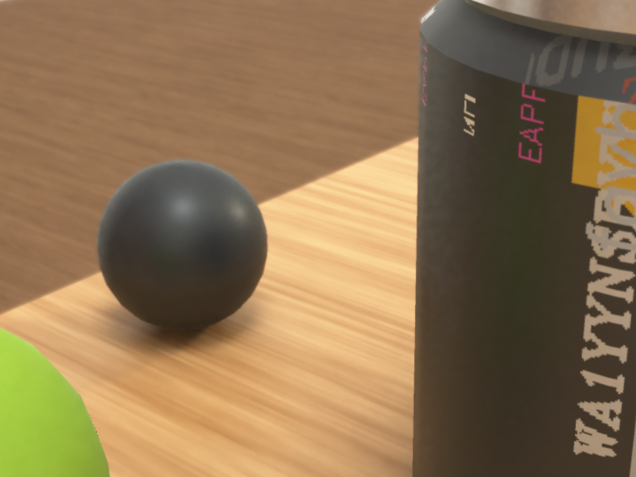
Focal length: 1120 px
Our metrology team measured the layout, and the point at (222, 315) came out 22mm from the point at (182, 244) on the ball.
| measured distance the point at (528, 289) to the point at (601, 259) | 12mm |
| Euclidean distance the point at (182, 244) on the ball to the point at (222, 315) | 22mm |
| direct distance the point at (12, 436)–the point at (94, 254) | 2280mm |
